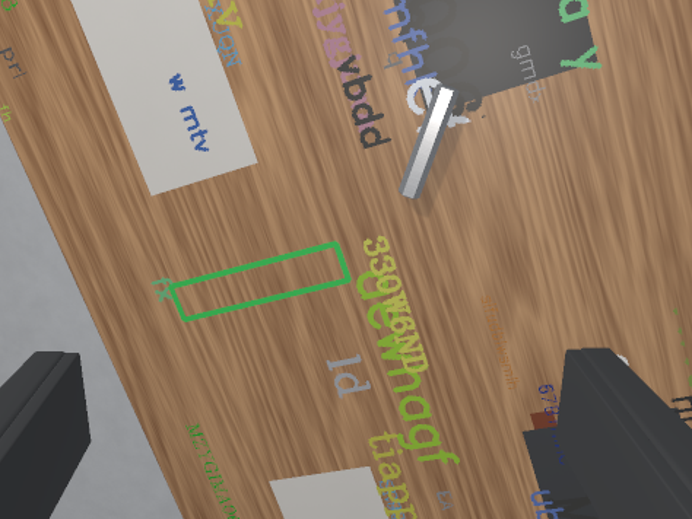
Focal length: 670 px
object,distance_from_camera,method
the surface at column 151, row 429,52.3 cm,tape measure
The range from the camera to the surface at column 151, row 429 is 52.3 cm.
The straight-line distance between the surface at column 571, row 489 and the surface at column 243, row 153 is 31.6 cm.
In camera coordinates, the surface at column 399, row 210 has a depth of 42.2 cm.
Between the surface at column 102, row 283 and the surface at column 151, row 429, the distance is 12.3 cm.
